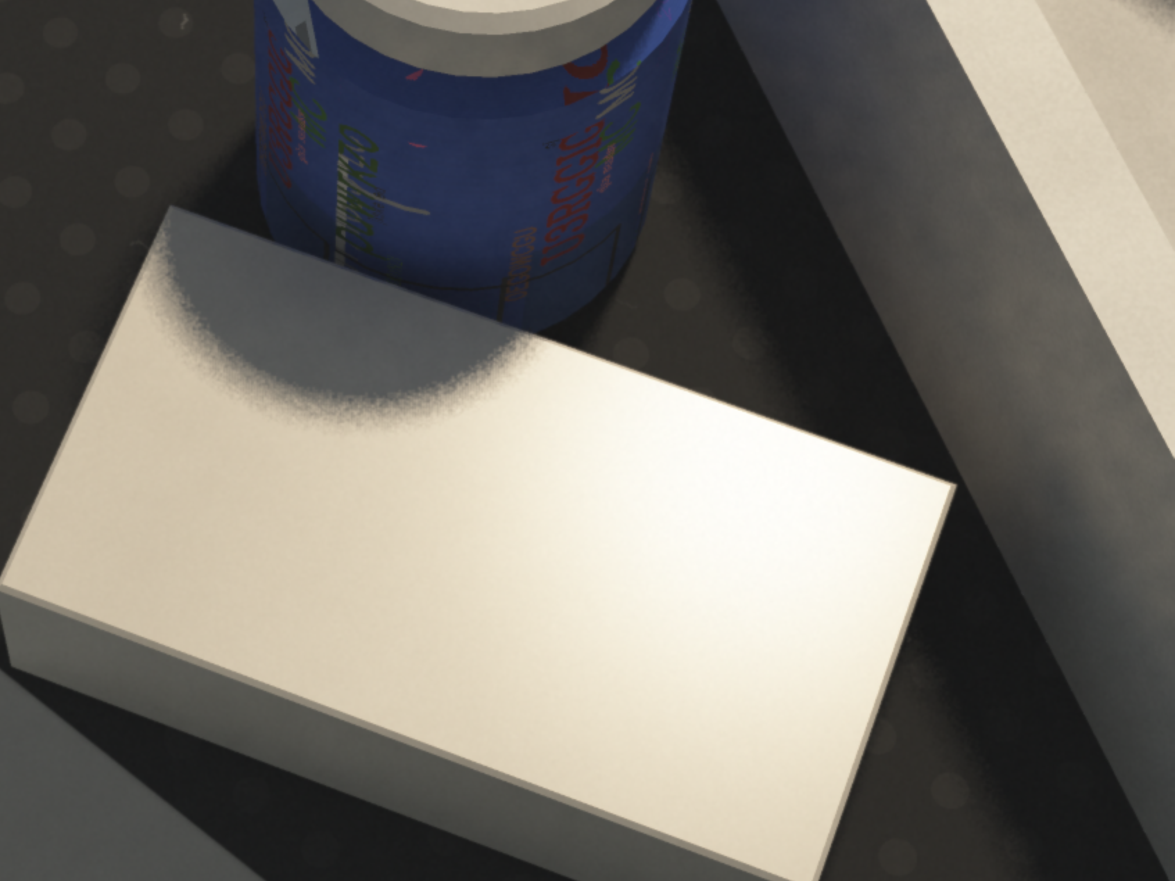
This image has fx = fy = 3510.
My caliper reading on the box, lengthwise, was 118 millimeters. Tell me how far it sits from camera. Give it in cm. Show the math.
Physical span ≈ 11.8 cm (given)
Edges: (70, 422), (873, 723)
Span in pixels = √((873 - 70)² + (723 - 422)²) = 858 px
Distance from the camera = focal length × physical span / span in pixels = 3510 × 11.8 / 858 = 48.3 cm
